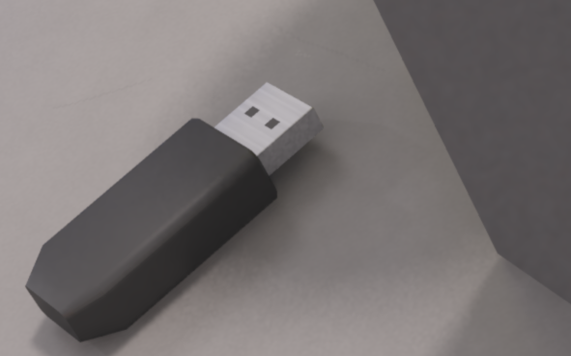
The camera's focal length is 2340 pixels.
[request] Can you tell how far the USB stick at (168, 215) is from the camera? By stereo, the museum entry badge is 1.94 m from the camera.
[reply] Around 0.332 m
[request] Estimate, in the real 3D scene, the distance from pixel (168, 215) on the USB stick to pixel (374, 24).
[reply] Around 0.052 m
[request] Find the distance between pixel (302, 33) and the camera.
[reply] Around 0.368 m
